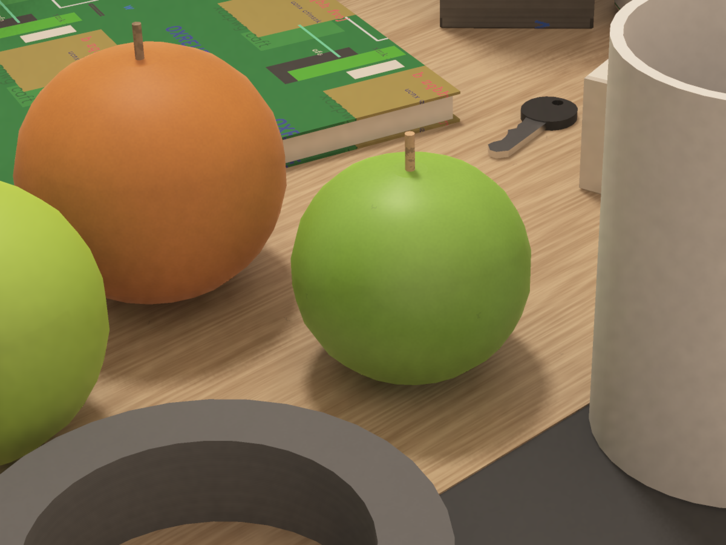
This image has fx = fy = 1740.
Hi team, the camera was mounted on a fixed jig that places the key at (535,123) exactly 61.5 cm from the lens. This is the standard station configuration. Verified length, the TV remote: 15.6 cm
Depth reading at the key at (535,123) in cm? 61.5 cm
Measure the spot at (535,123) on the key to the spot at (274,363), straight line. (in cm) around 16.6 cm
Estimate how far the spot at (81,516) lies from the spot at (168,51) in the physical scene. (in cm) around 15 cm
